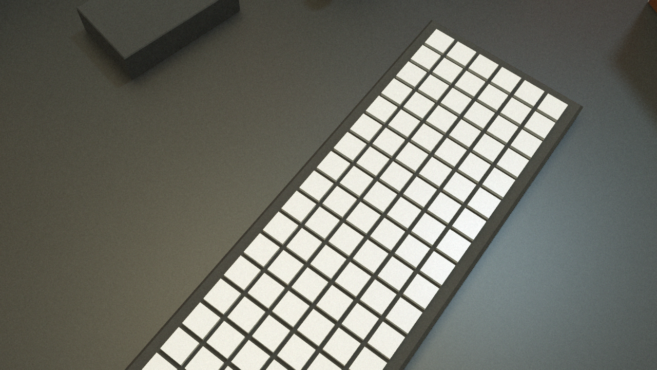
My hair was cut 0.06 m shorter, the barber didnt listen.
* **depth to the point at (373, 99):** 0.497 m
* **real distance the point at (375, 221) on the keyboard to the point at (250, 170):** 0.097 m
